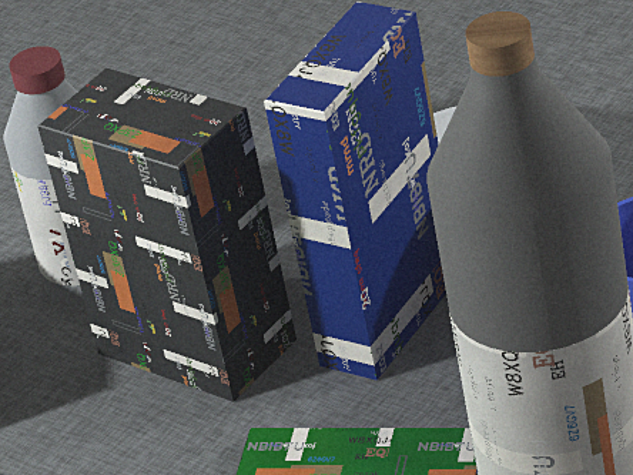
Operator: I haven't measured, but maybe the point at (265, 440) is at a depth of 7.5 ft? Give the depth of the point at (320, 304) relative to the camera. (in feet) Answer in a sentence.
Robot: The z-distance from the camera to the point at (320, 304) is 5.5 ft.
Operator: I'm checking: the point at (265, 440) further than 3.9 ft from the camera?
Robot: yes
